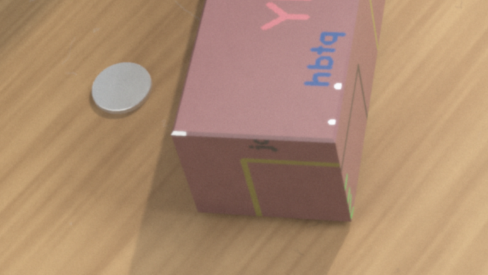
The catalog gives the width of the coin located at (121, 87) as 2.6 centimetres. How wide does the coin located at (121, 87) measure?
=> According to the information above, 2.6 centimetres.
